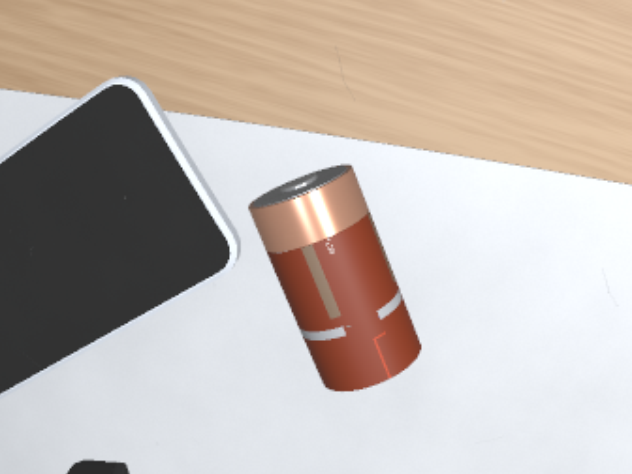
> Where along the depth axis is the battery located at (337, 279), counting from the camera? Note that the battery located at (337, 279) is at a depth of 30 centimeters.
30 centimeters
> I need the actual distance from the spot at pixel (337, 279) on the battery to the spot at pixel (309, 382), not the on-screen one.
8.2 centimeters
